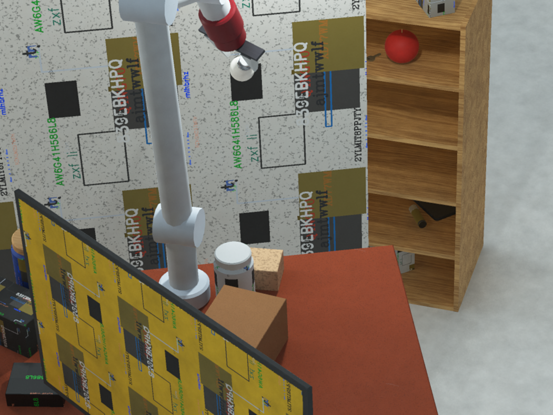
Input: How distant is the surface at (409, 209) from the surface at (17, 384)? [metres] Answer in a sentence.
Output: That's roughly 1.77 m.
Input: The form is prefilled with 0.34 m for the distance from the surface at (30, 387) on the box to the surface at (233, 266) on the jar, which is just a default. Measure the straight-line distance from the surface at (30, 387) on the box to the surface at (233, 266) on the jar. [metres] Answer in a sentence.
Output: It comes to 0.37 m.
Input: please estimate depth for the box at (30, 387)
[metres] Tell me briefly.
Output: Approximately 2.79 m.
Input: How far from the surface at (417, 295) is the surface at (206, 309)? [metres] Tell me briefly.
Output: approx 1.5 m
